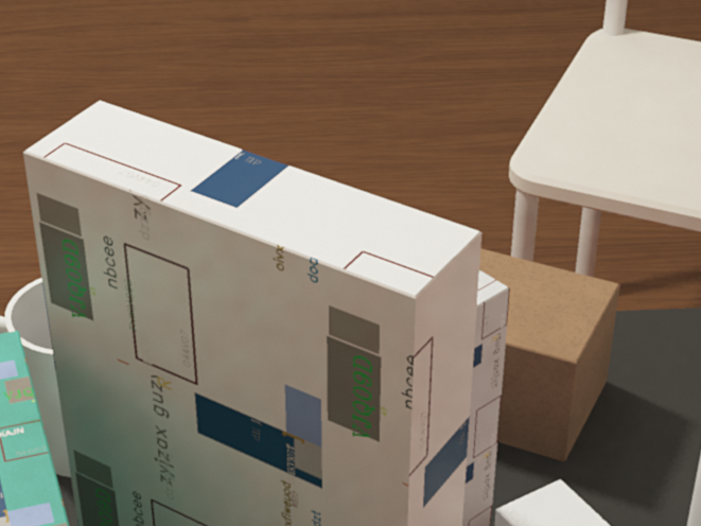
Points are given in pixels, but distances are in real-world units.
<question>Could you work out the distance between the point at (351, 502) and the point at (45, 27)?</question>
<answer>2.699 m.</answer>
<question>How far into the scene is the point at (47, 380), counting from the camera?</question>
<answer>0.841 m.</answer>
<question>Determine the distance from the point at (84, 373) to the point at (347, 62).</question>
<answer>2.425 m.</answer>
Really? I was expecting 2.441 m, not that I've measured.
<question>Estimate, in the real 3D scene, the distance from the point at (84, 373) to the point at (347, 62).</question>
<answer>2.425 m.</answer>
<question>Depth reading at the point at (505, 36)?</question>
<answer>3.189 m.</answer>
